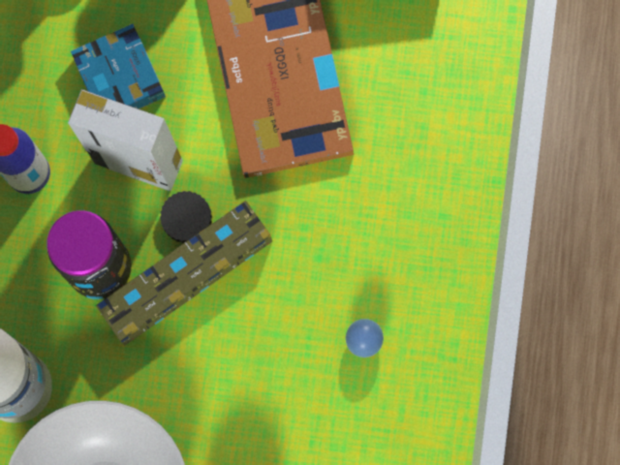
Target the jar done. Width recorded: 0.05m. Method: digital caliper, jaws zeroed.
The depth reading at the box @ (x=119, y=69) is 1.5m.
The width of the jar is 0.05m.
